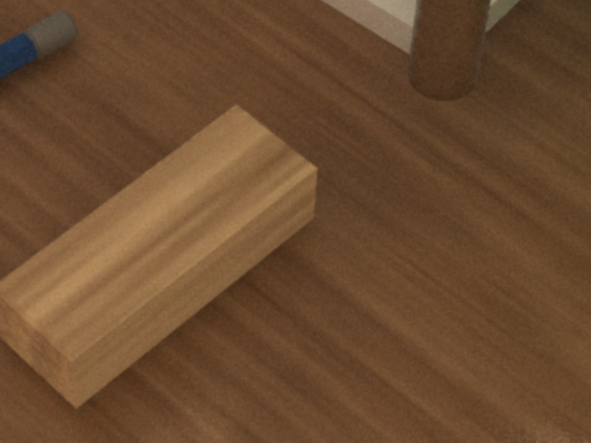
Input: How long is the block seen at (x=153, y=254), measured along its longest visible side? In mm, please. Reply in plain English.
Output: It comes to about 80 millimetres.
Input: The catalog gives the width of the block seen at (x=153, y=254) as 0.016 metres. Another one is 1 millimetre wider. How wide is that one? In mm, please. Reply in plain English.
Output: It works out to 17 millimetres.
